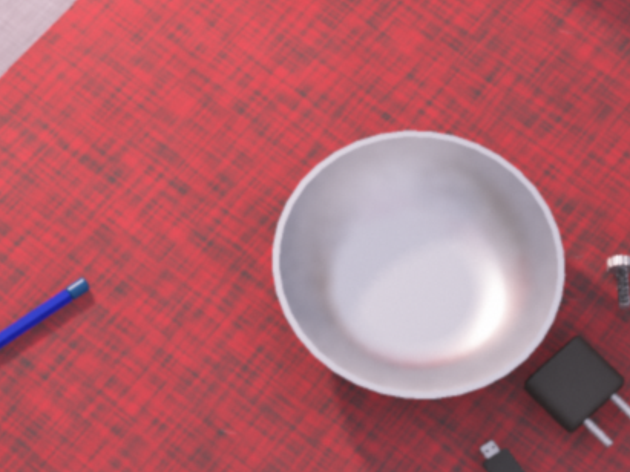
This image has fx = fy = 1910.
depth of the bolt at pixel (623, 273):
37 inches
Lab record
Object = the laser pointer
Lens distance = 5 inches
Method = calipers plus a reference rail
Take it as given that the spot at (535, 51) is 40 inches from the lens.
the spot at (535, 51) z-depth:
40 inches
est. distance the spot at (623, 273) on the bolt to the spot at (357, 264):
5 inches
